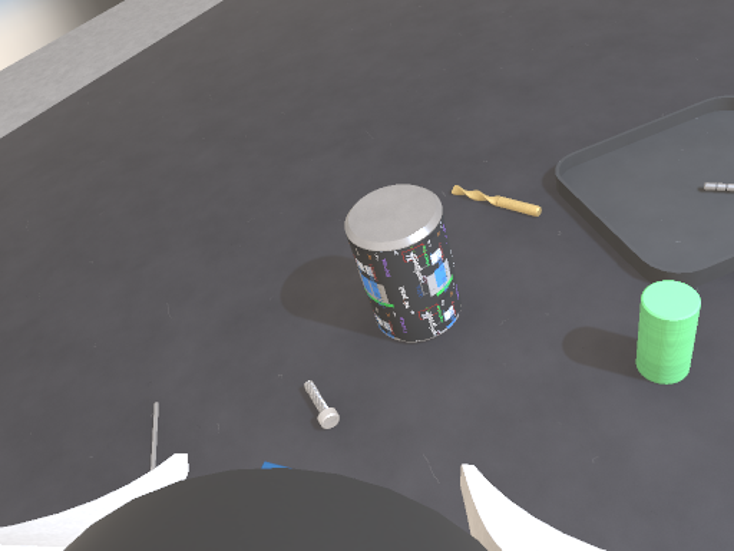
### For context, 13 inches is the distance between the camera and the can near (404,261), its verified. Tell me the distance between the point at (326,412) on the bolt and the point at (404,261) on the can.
3.6 inches

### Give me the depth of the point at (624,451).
11.8 inches

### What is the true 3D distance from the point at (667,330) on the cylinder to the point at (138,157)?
20.4 inches

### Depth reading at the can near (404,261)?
13 inches

